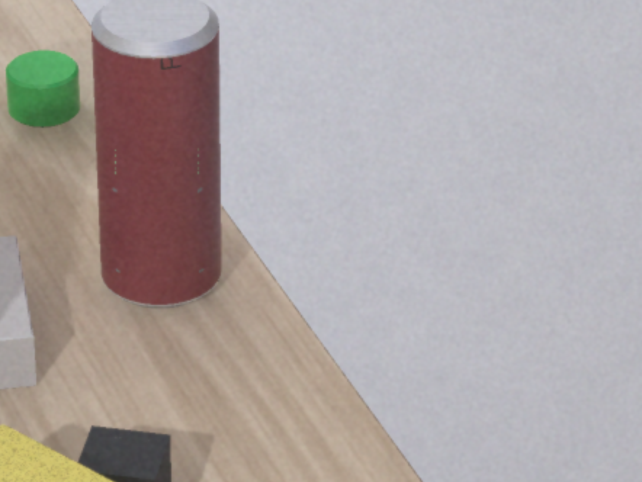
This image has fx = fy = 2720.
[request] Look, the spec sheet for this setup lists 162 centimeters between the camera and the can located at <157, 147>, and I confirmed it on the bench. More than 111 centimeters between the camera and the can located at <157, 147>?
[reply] Yes
